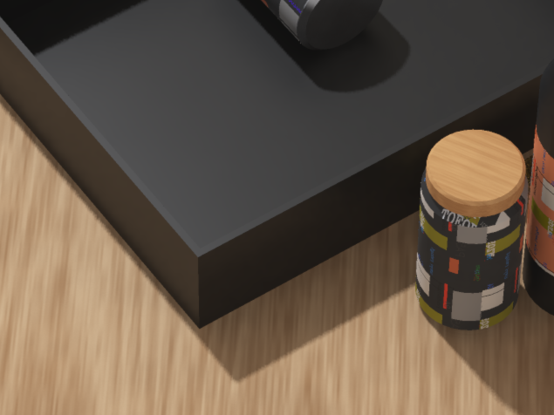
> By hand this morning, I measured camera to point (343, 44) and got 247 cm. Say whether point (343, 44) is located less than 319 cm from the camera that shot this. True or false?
true
